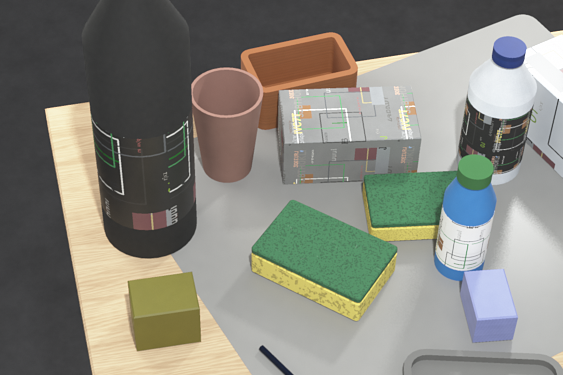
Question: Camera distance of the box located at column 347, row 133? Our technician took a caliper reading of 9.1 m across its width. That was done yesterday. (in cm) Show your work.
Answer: 9.1 m can't be right, so I'll go by the picture.
Real span ≈ 9.1 cm
Edges: (347, 88), (351, 181)
Span in pixels = √((351 - 347)² + (181 - 88)²) = 93 px
Focal length ≈ 1340 px
Distance = focal length · real span / span in pixels = 1340 · 9.1 / 93 = 131.1 cm
